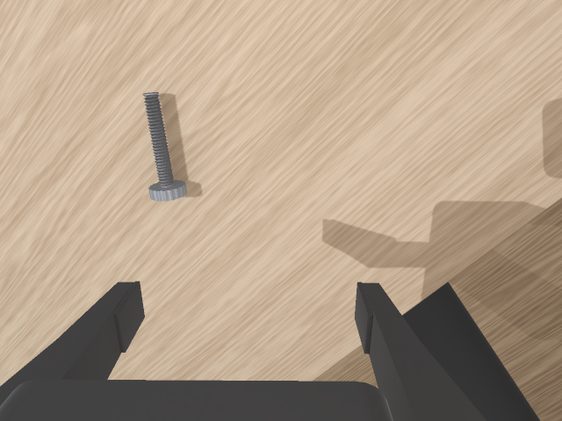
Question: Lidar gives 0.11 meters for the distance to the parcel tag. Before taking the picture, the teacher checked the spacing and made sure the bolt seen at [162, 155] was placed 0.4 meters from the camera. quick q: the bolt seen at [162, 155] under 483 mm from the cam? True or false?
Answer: true

